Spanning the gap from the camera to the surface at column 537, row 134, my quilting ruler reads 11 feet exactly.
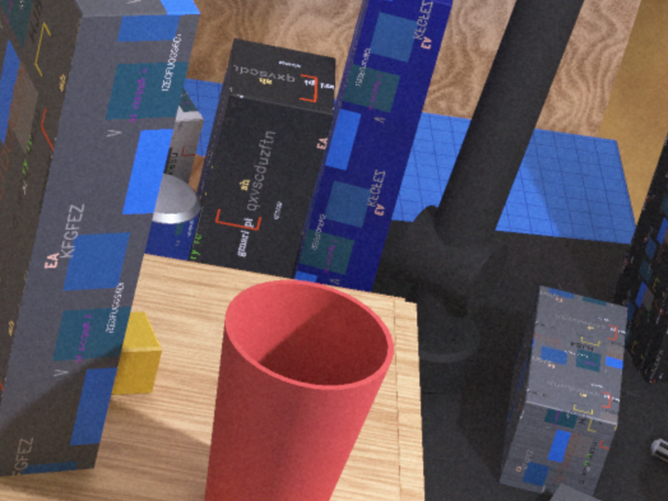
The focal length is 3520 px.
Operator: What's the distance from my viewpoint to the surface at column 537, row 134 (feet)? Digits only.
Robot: 11
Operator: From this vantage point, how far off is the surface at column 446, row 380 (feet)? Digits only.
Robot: 9.8
